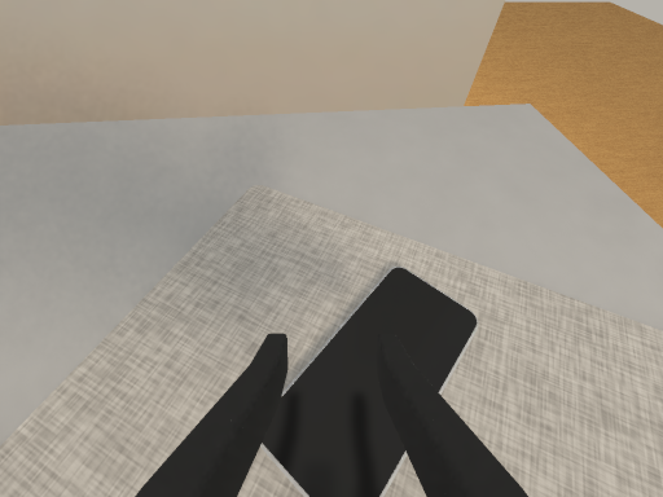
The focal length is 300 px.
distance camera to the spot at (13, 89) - 479 millimetres
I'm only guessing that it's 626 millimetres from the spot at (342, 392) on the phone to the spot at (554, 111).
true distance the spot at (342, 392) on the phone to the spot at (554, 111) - 2820 millimetres
